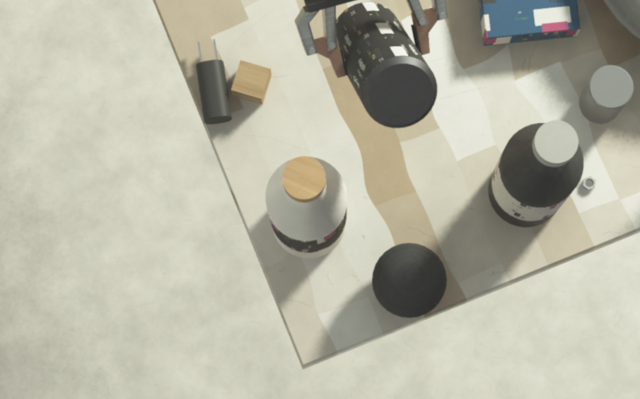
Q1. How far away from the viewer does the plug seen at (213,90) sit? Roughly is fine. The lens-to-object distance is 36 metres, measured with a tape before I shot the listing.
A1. It looks closer to 1.6 metres, so I'd double-check that 36 metres.

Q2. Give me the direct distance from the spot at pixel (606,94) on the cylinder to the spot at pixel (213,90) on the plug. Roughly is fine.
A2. 0.3 metres

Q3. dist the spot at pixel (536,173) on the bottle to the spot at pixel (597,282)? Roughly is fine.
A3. 1 metre

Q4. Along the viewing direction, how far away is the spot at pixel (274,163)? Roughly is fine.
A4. 1.6 metres

